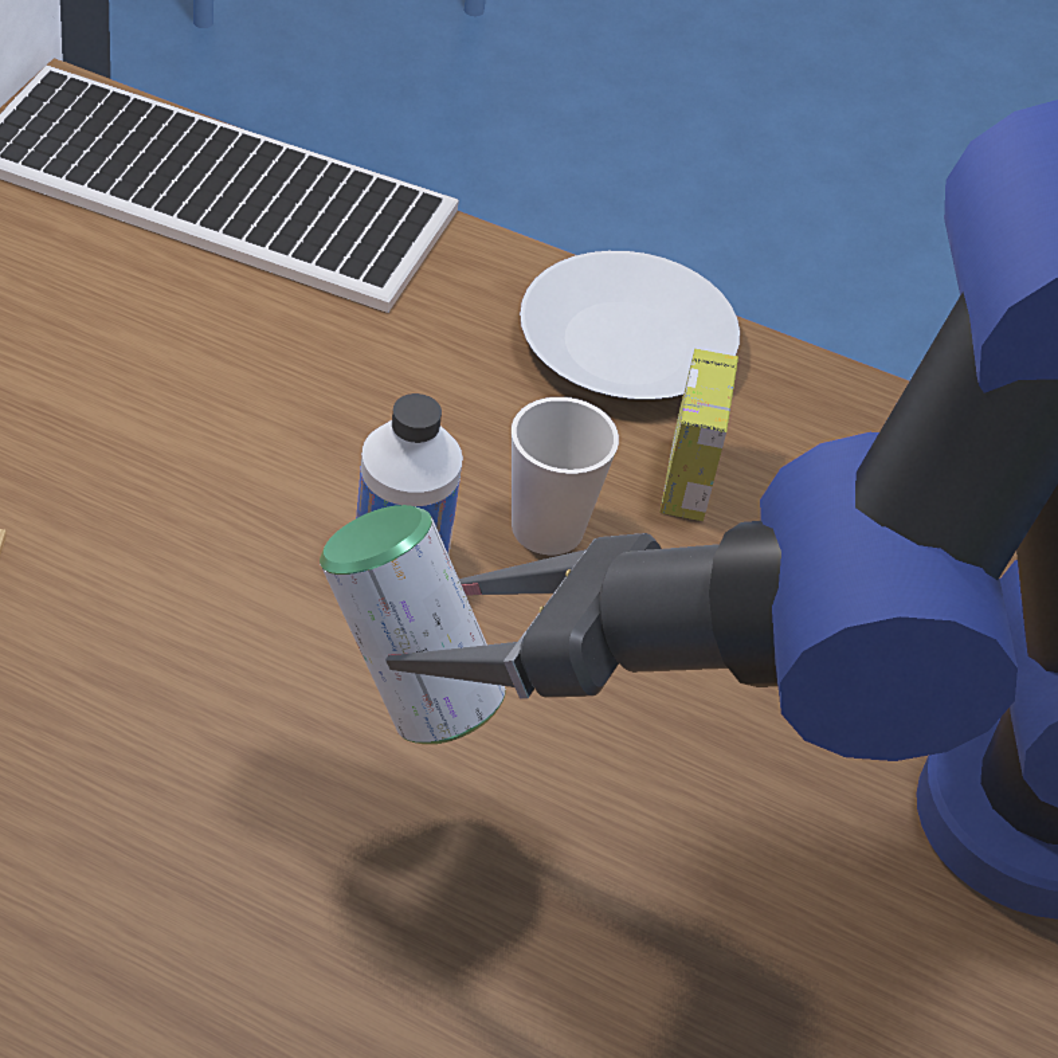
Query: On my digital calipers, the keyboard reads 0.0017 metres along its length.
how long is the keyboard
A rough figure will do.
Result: That 0.0017 metres doesn't fit this picture. I'd estimate 0.4 metres.
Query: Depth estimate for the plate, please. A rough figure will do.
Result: About 1.6 metres from the camera.
